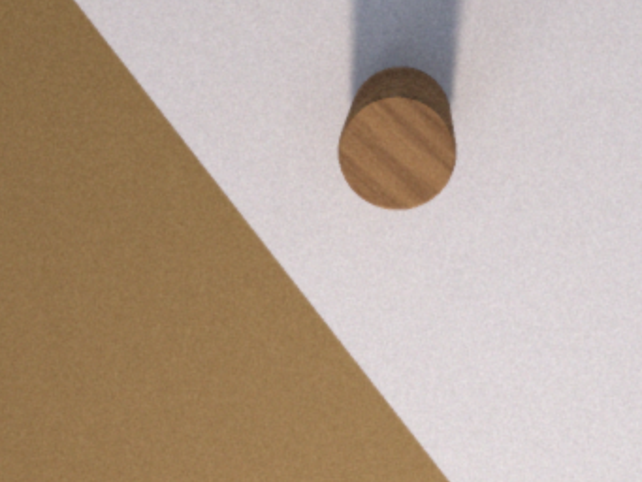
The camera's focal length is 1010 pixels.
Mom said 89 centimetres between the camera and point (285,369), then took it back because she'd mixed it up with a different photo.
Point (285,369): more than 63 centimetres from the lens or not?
No.
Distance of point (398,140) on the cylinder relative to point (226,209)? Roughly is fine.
11 centimetres.
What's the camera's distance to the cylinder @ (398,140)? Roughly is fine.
34 centimetres.
